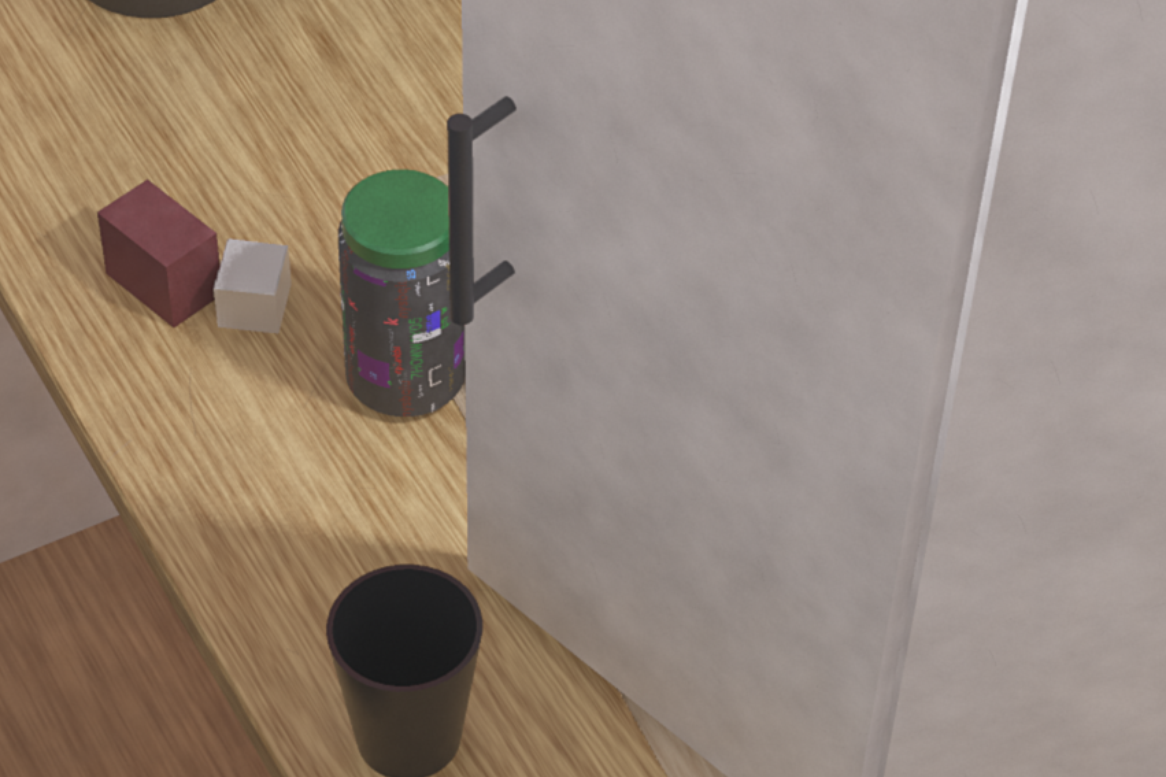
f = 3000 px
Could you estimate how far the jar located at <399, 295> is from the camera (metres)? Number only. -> 1.57
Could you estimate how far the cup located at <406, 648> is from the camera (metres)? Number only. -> 1.52
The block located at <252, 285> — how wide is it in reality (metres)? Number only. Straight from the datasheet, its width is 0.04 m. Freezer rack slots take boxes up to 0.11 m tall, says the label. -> 0.04
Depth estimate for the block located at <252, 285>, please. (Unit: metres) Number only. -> 1.67
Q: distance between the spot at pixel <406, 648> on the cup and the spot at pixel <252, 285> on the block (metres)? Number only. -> 0.26
